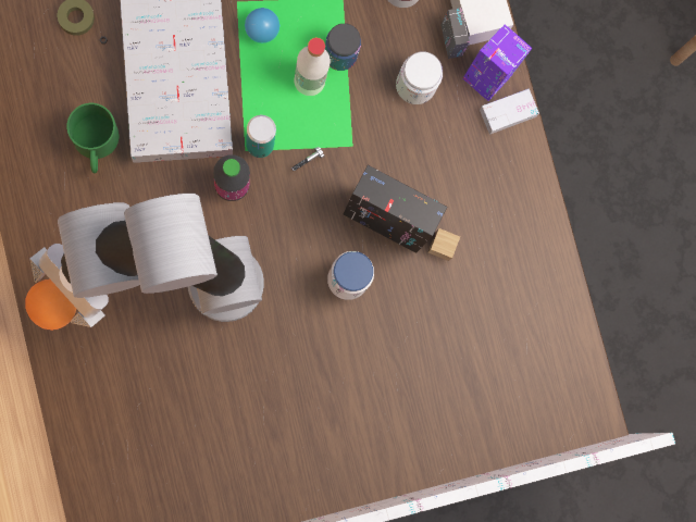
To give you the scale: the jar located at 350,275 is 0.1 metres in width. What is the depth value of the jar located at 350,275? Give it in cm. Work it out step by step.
True span = 10.0 cm (your figure)
Edges: (332, 266), (369, 284)
Span in pixels = √((369 − 332)² + (284 − 266)²) = 41 px
Focal length ≈ 1360 px
Distance from the camera = focal length × true span ÷ span in pixels = 1360 × 10.0 ÷ 41 = 331.7 cm
